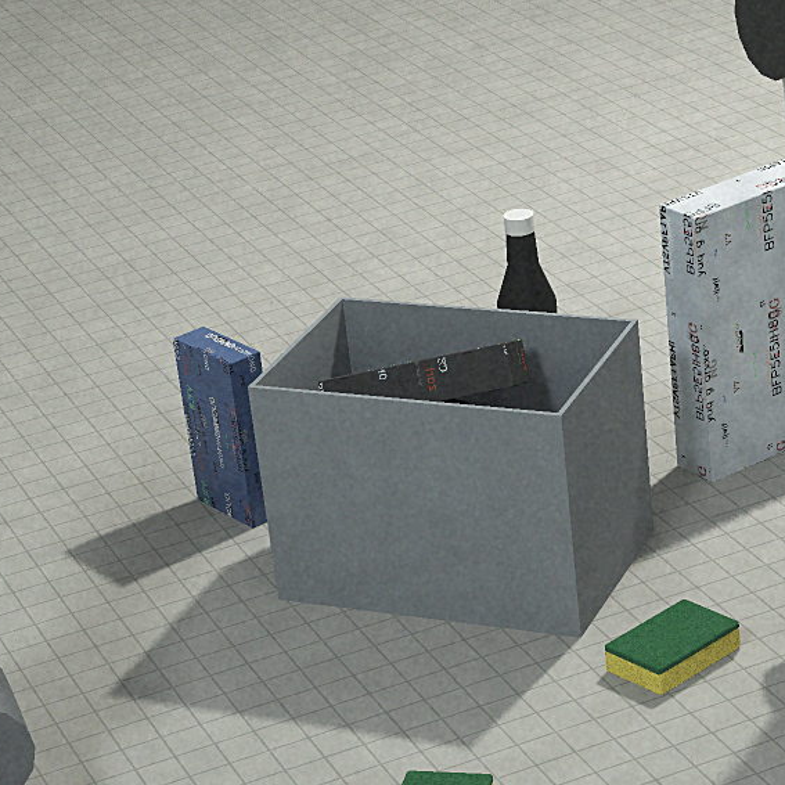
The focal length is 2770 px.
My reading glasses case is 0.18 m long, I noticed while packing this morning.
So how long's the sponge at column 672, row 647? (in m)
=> Roughly 0.11 m.
